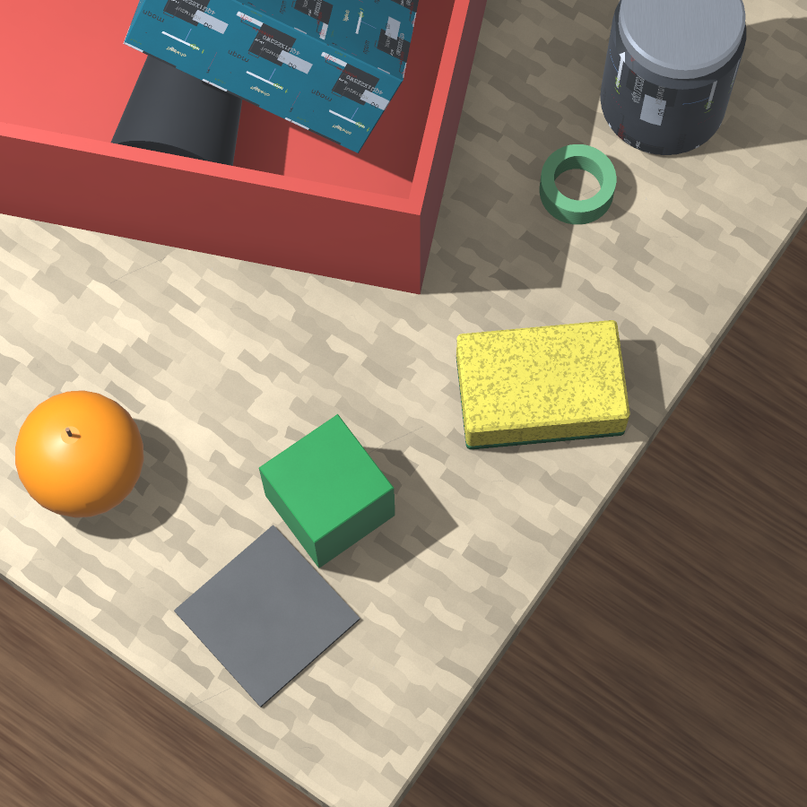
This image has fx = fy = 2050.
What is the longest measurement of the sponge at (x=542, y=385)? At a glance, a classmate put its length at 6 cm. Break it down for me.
Depth: about 126.3 cm
Edges: (460, 392), (624, 377)
Span in the image = sqrt((624 - 460)^2 + (392 - 377)^2) = 165 px
Physical span = depth * span in the image / focal length = 126.3 * 165 / 2050 = 10.2 cm
